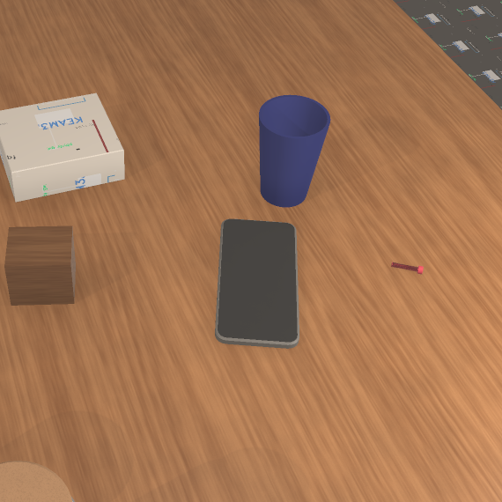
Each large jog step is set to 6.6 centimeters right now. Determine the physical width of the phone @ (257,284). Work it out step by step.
Distance ≈ 80.4 cm
Edges: (217, 281), (296, 285)
Size in pixels = √((296 − 217)² + (285 − 281)²) = 79 px
Focal length ≈ 880 px
Real size = distance × size in pixels / focal length = 80.4 × 79 / 880 = 7.2 cm
